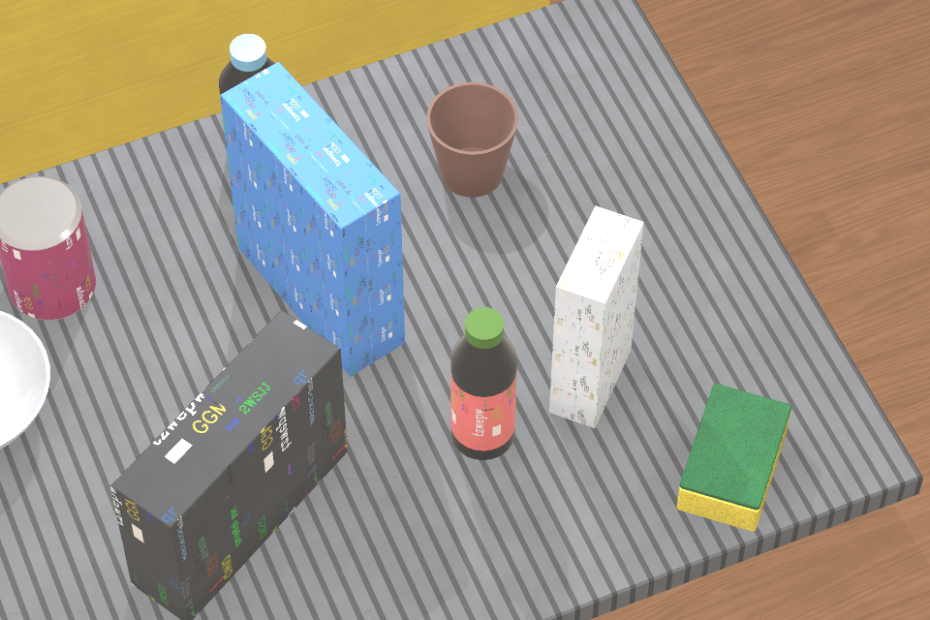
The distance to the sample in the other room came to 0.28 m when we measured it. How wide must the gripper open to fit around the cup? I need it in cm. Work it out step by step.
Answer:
Depth ≈ 224.7 cm
Endpoints: (427, 126), (510, 150)
Size in the image = sqrt((510 - 427)^2 + (150 - 126)^2) = 86 px
Focal length ≈ 2650 px
Actual size = depth * size in the image / focal length = 224.7 * 86 / 2650 = 7.3 cm
